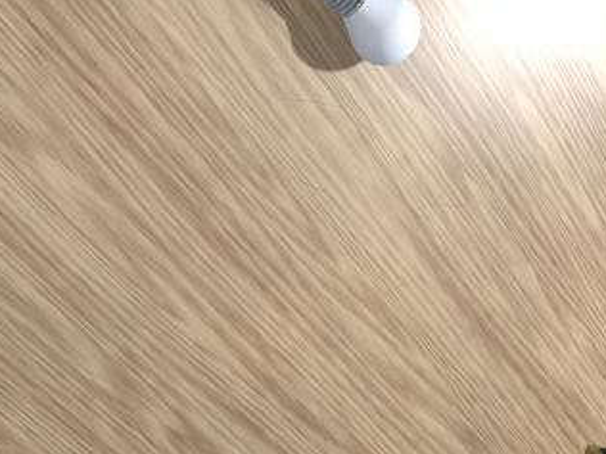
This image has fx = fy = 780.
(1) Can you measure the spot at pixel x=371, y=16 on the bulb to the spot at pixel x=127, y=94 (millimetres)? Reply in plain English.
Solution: Around 78 millimeters, point to point.
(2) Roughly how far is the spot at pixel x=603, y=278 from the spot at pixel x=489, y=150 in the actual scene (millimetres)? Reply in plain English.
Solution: Roughly 84 millimeters in a straight line.
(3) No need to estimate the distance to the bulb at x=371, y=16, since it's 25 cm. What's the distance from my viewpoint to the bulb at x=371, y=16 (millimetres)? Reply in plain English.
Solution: No need to estimate: it's 250 millimeters.
